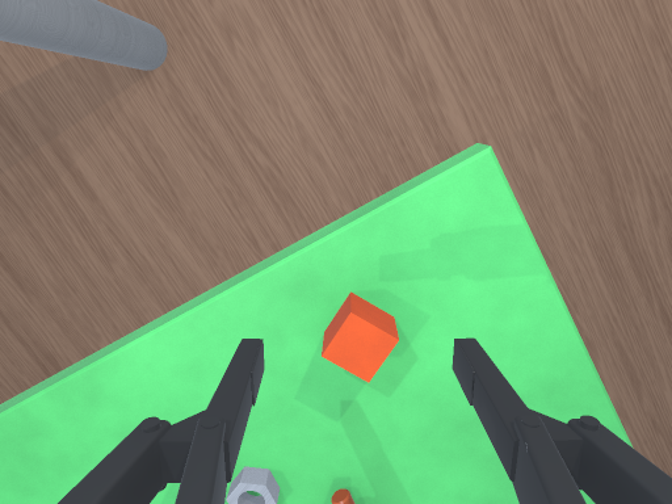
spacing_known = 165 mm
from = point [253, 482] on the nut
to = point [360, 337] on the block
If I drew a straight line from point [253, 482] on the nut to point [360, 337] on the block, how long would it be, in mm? 165 mm
